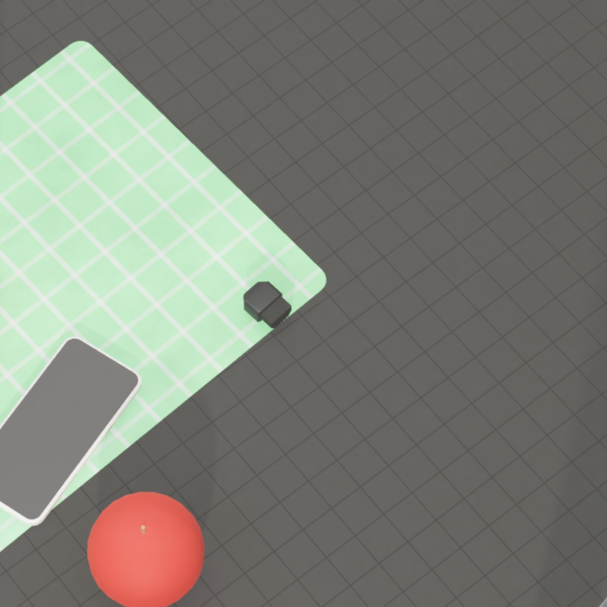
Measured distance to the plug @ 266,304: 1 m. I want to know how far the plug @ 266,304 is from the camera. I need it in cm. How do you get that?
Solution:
Distance = 100.0 cm (your figure)
There's nothing to calculate: the depth is 100.0 cm.
